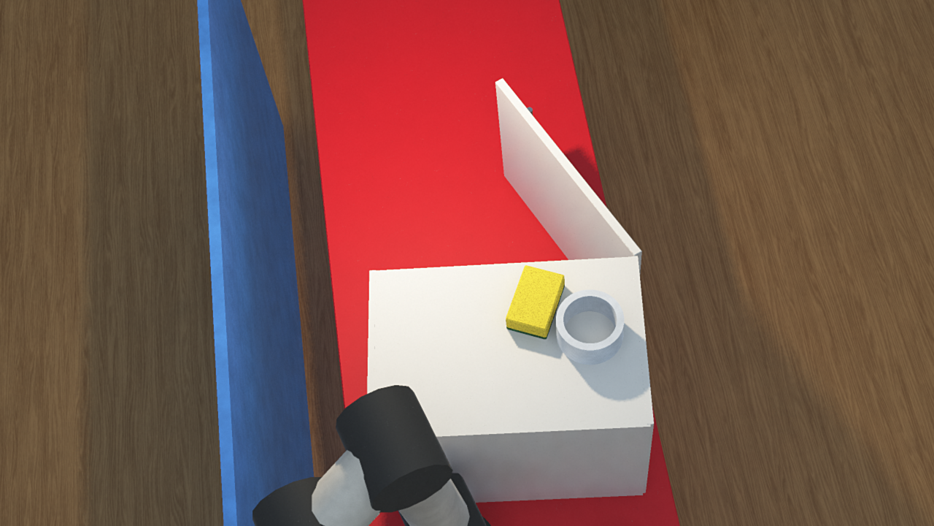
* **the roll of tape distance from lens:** 1.9 m
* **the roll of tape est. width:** 0.1 m
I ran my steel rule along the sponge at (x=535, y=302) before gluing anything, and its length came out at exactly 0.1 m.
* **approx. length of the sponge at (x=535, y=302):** 0.1 m
